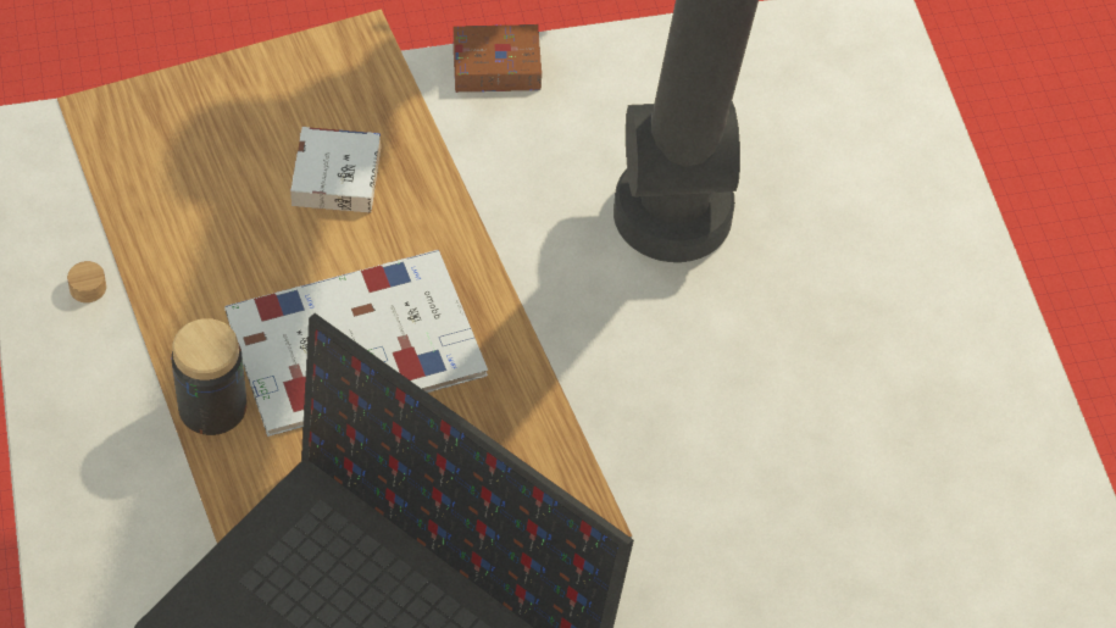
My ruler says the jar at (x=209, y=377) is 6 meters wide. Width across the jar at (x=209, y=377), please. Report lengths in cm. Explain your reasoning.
6 meters can't be right, so I'll go by the picture.
Distance from the camera: about 226.6 cm
Opposite edges: (175, 381), (242, 372)
Size in pixels = sqrt((242 - 175)^2 + (381 - 372)^2) = 68 px
Focal length: about 2470 px
Actual size = distance from the camera * size in pixels / focal length = 226.6 * 68 / 2470 = 6.2 cm
